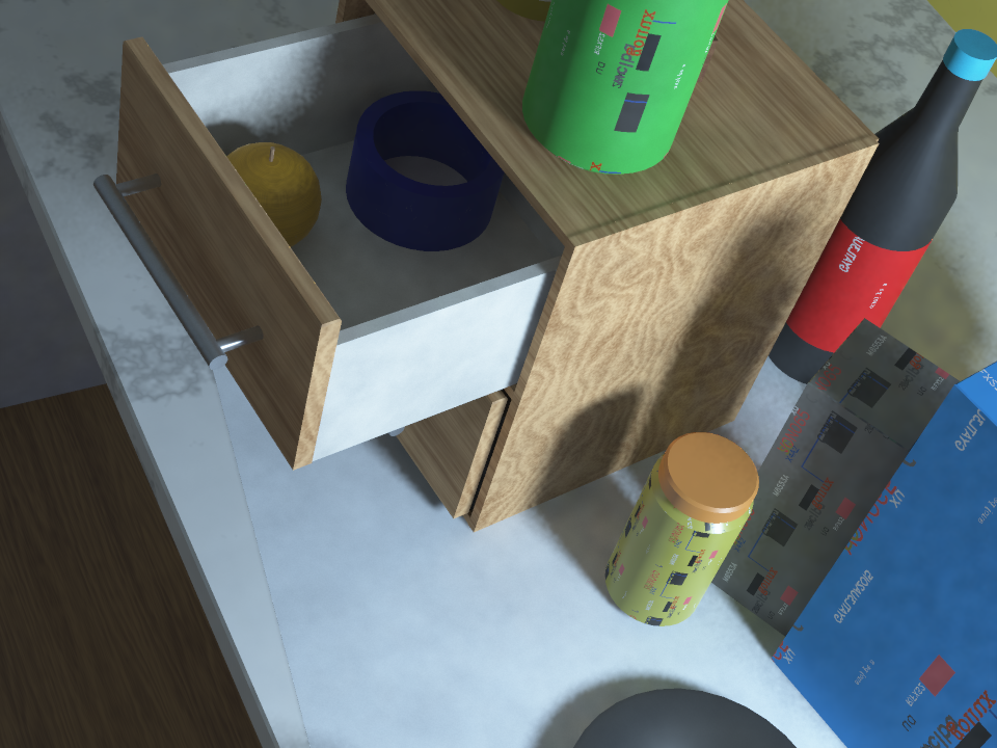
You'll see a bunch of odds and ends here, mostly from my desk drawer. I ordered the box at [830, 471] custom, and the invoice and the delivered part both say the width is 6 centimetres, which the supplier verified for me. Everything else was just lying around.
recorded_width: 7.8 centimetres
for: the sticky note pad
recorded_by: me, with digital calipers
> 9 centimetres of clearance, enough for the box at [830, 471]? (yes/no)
yes
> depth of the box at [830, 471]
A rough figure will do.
86 centimetres
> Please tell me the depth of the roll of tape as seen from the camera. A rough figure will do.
89 centimetres
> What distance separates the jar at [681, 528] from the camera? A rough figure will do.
87 centimetres
